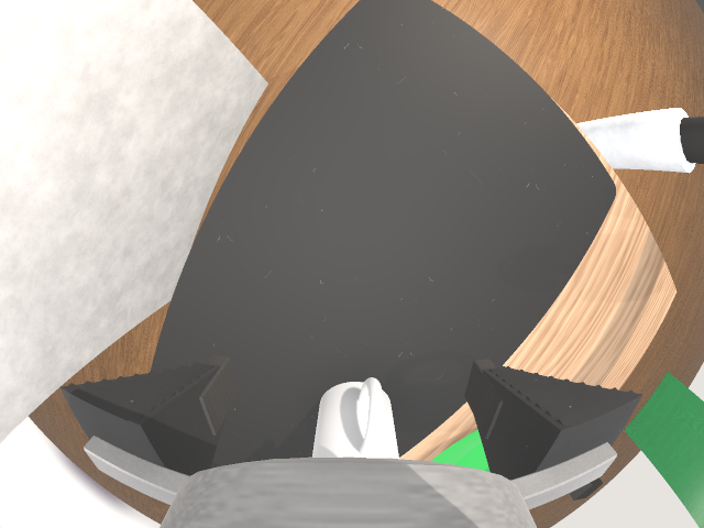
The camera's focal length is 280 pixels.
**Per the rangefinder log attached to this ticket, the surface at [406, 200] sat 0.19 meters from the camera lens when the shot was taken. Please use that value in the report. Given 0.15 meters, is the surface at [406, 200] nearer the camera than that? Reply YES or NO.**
NO

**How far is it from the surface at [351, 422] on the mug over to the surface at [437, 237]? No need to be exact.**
It comes to 0.15 meters.

